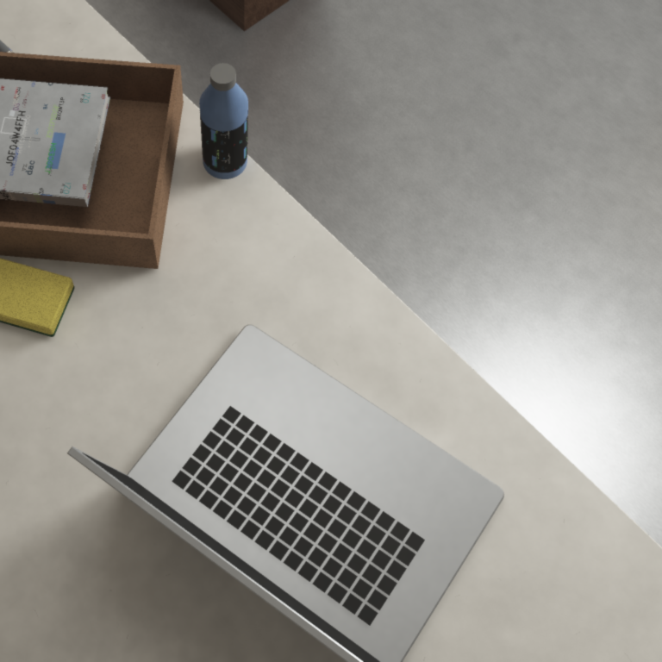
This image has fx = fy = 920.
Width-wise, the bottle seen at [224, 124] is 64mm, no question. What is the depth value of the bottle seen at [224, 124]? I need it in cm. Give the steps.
True span ≈ 6.4 cm (as stated)
Edge pixels: (200, 121), (247, 121)
Span in pixels = 247 − 200 = 47 px
Depth = focal length × true span / span in pixels = 920 × 6.4 / 47 = 125.3 cm
